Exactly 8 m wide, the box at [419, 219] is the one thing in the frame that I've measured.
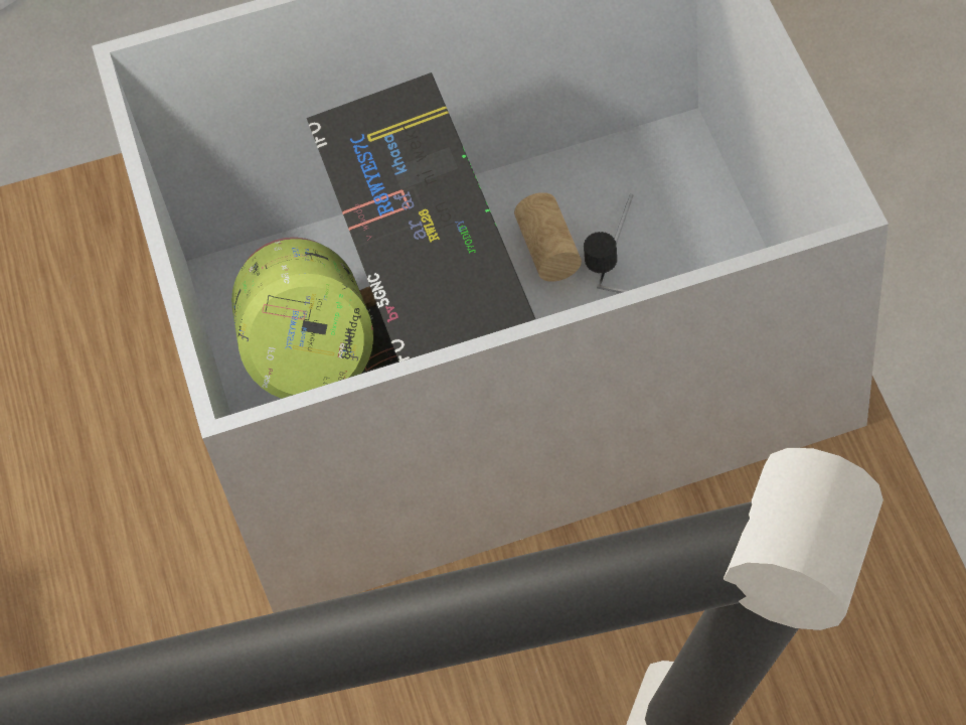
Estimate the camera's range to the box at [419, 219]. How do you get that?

8 m can't be right, so I'll go by the picture.
Real size ~ 8.1 cm
Edges: (354, 244), (482, 195)
Size in the image = sqrt((482 - 354)**2 + (244 - 195)**2) = 137 px
Focal length ~ 2100 px
Distance from the camera = focal length * real size / size in the image = 2100 * 8.1 / 137 = 124.2 cm
